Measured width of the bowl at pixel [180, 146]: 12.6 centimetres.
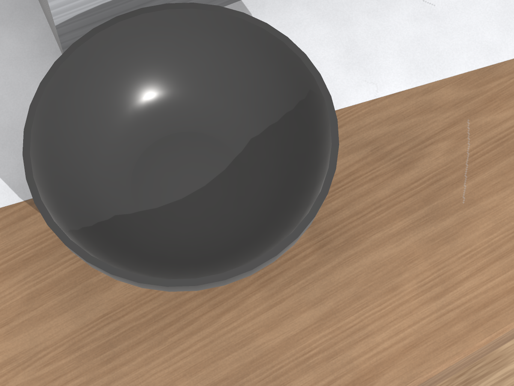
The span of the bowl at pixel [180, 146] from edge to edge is 12.6 centimetres.
